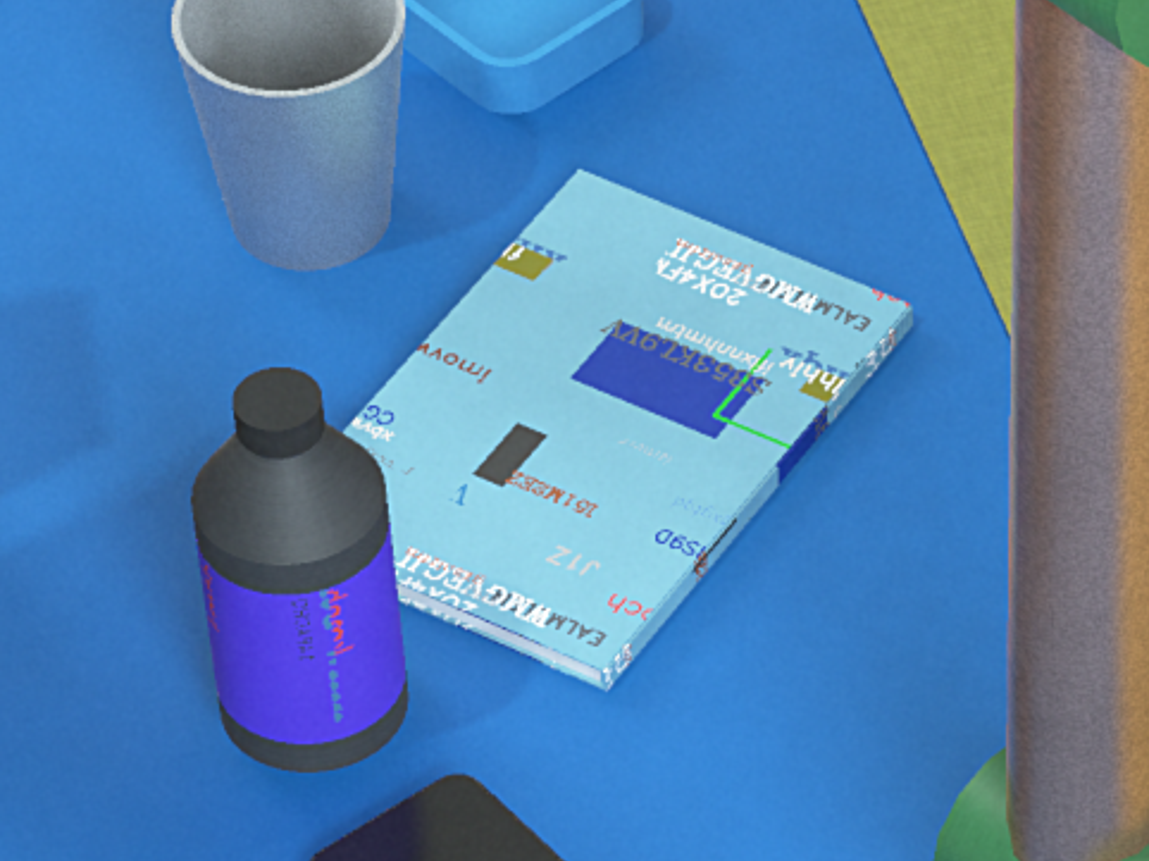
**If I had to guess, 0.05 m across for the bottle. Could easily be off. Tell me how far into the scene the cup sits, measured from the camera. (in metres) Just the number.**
2.57

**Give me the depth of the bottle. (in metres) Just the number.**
2.42

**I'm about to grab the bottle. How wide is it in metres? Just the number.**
0.06

